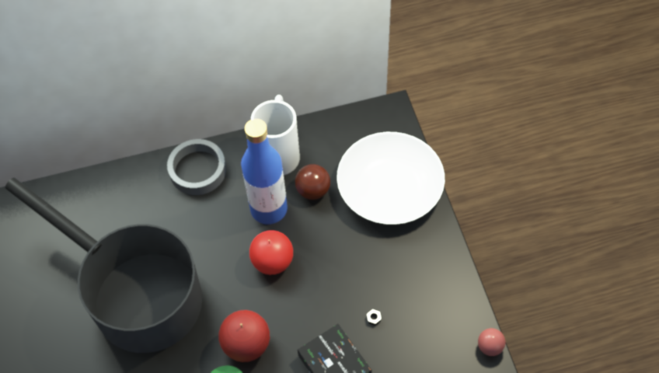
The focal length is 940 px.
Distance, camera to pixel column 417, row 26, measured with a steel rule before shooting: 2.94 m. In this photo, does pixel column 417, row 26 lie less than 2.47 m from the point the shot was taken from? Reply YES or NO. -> NO
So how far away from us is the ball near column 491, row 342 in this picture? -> ~1.6 m
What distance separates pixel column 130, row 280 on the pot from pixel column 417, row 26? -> ~1.53 m
